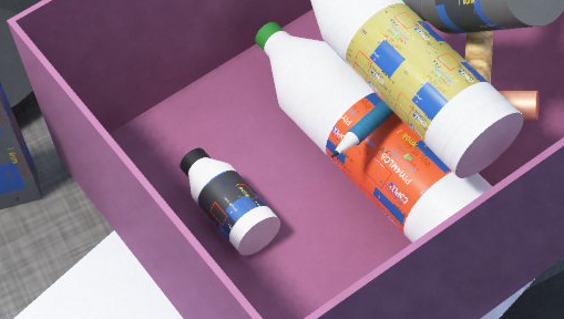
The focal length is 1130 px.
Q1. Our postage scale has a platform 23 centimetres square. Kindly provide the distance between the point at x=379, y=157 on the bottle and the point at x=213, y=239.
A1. Roughly 18.3 centimetres in a straight line.

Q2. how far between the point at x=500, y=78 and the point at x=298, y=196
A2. ~25.3 centimetres

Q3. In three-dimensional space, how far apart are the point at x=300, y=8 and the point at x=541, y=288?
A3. Roughly 101.3 centimetres in a straight line.

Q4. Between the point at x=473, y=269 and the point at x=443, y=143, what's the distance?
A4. Around 10.9 centimetres.

